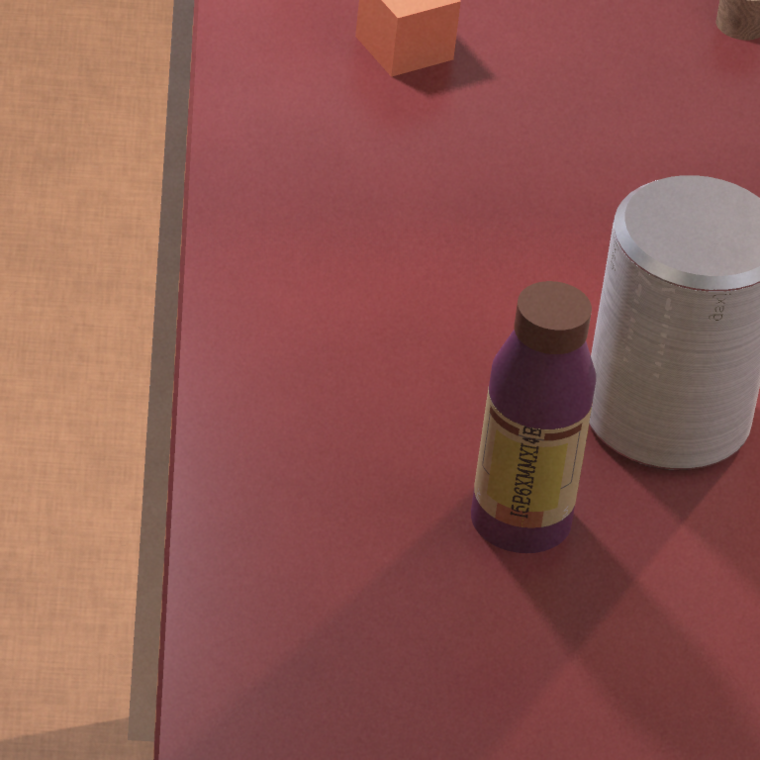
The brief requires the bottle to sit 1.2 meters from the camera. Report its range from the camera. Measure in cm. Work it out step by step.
Physical size ≈ 4.3 cm
Edges: (485, 408), (588, 425)
Size in the image = √((588 - 485)² + (425 - 408)²) = 104 px
Focal length ≈ 3700 px
Depth = focal length · physical size / size in the image = 3700 · 4.3 / 104 = 153.0 cm
